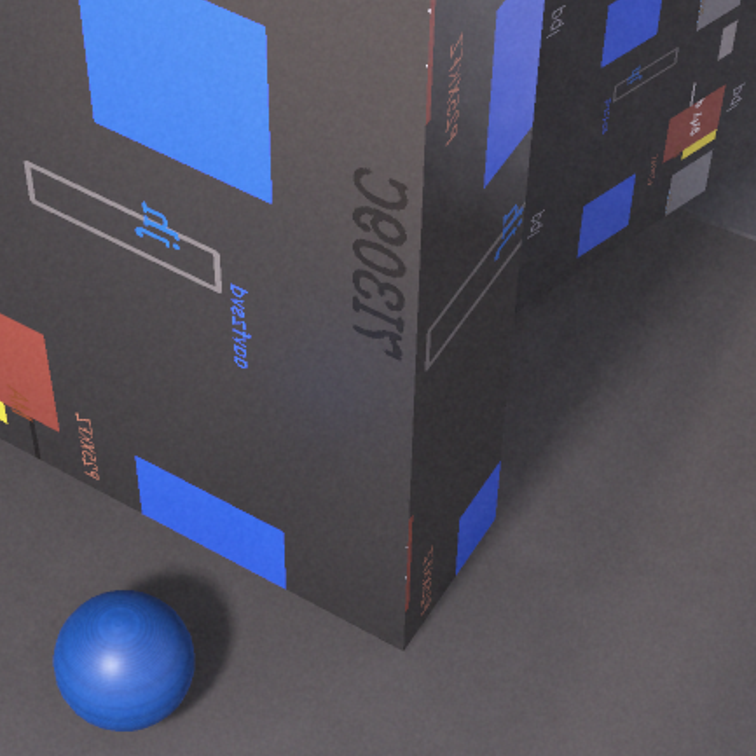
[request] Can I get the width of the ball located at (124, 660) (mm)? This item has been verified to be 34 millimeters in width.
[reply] 34
